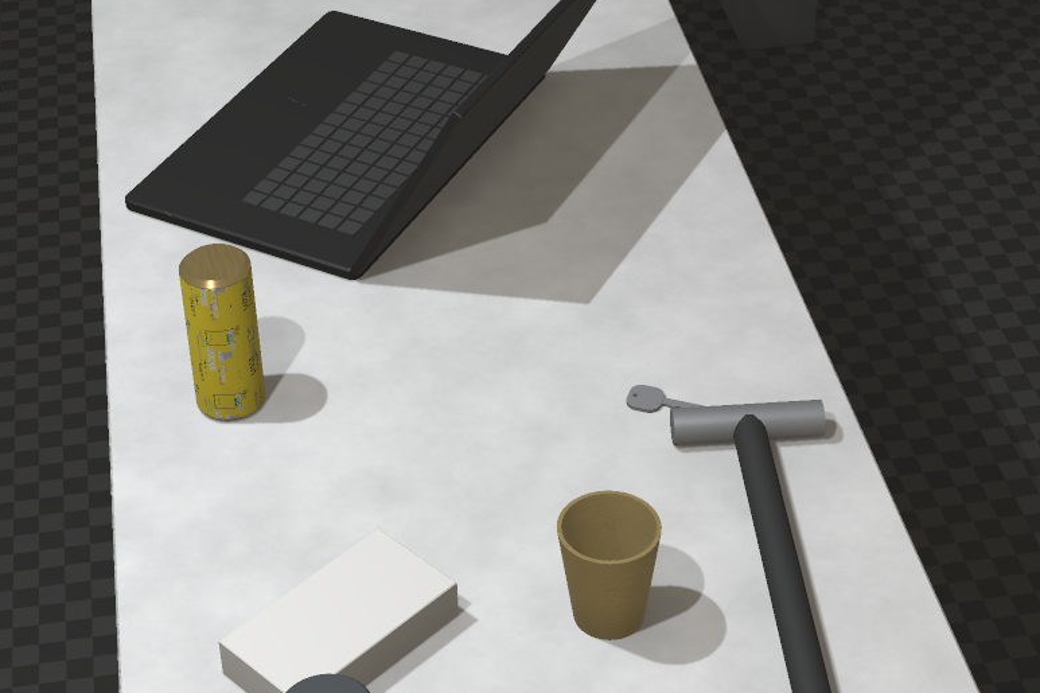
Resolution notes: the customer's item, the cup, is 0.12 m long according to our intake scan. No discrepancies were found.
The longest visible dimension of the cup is 0.12 m.
